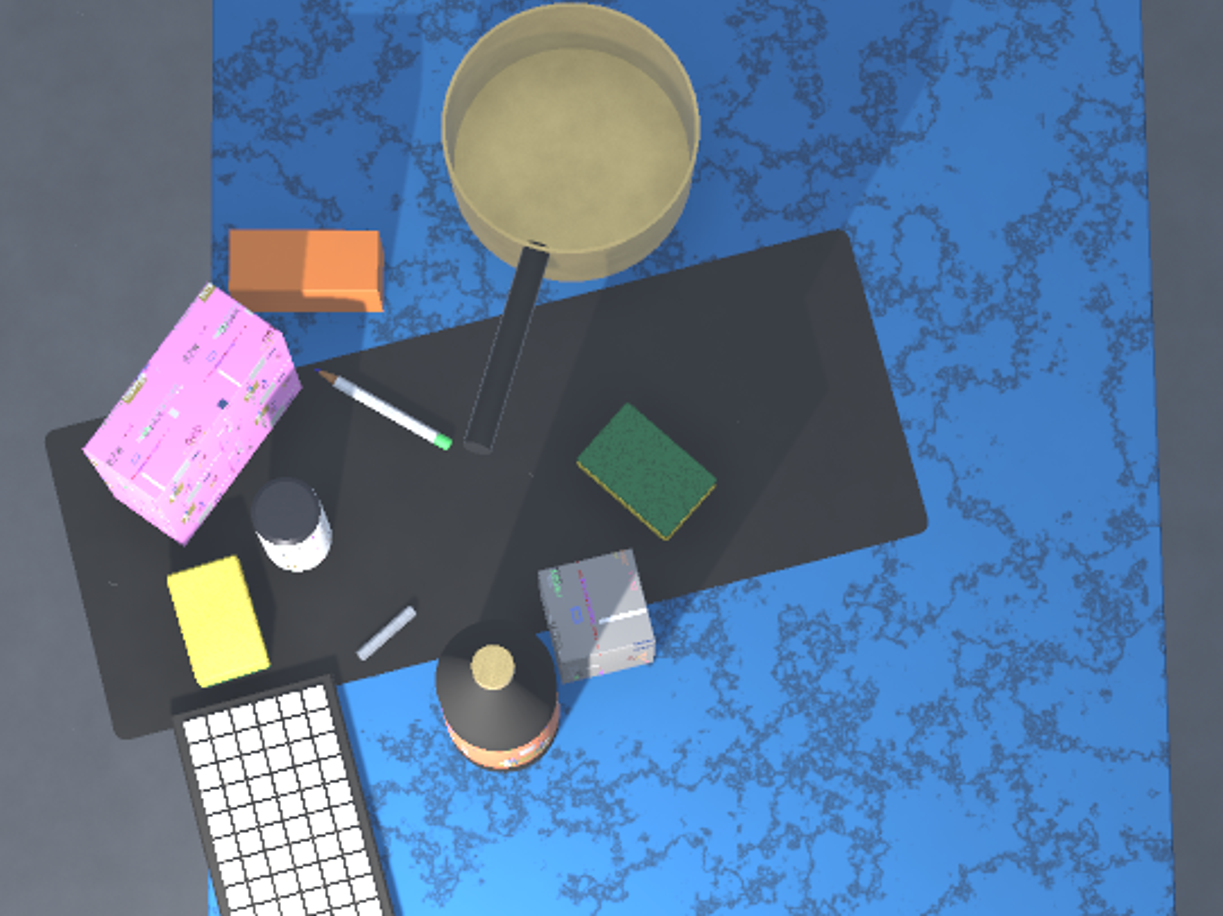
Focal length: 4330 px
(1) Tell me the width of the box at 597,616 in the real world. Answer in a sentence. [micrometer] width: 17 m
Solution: About 0.07 m, going by the photo. Is 17 m a typo?
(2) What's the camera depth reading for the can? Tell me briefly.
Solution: Approximately 3.27 m.
